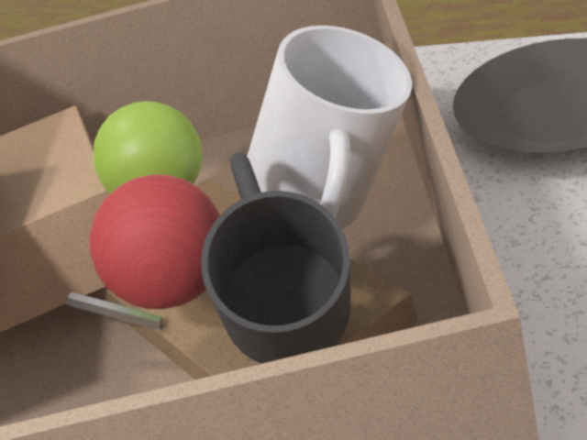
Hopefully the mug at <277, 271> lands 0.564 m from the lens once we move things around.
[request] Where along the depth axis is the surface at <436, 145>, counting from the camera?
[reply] 0.531 m
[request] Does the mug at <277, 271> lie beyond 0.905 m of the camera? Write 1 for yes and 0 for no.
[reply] 0
